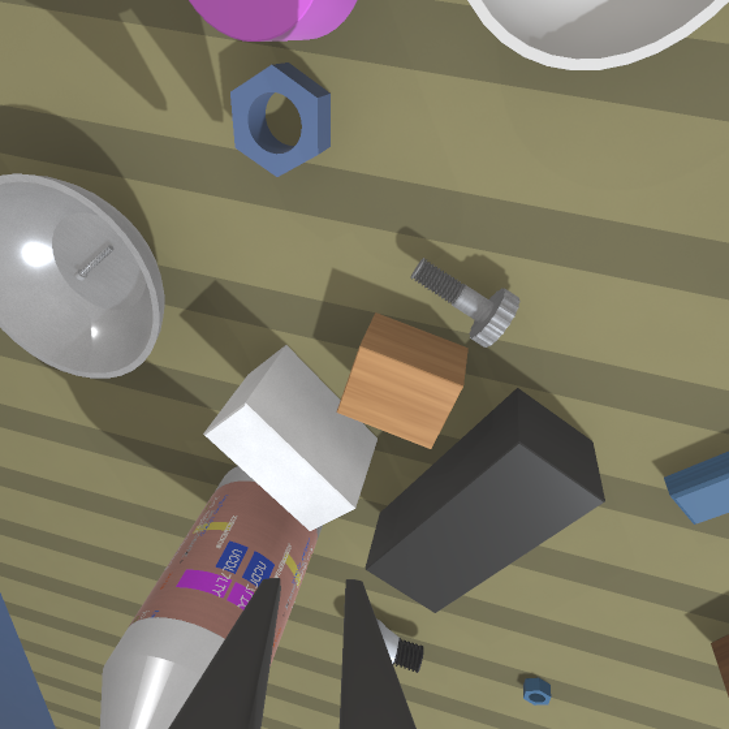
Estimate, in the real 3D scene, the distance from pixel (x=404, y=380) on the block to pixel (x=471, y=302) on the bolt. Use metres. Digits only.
0.041
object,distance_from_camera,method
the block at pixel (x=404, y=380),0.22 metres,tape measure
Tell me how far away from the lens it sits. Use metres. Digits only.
0.22
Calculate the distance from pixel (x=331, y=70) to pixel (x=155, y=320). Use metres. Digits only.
0.123
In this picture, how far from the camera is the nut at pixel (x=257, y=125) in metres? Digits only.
0.202
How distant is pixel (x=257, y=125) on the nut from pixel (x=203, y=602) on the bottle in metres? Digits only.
0.198
